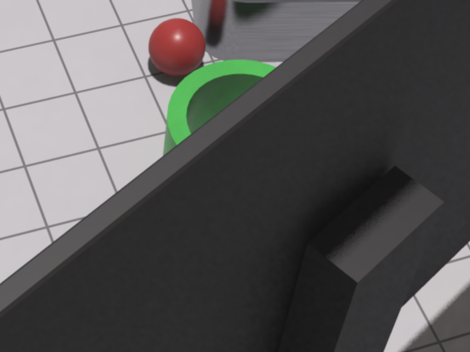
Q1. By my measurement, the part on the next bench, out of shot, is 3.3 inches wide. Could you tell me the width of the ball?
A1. 1.5 inches

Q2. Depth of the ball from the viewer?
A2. 35.4 inches

